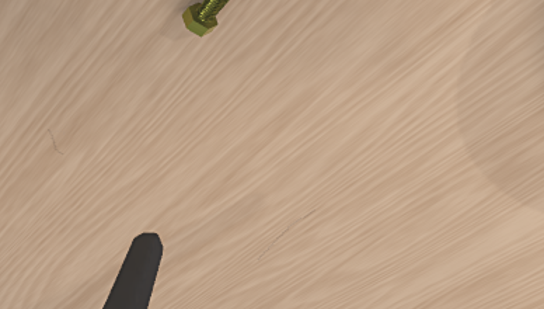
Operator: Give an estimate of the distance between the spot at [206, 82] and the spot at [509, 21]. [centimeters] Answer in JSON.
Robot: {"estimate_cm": 9}
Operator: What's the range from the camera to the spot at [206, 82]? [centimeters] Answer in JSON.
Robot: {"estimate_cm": 19.8}
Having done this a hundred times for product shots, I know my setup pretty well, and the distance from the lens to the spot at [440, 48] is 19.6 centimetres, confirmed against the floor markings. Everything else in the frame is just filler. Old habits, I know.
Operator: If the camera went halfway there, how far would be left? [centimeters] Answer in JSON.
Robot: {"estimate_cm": 9.8}
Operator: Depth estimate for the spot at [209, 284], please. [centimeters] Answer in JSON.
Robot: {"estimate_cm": 31.8}
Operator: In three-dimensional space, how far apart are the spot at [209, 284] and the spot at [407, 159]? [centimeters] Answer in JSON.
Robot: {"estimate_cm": 12.5}
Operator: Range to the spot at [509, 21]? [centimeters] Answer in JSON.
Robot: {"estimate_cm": 18.5}
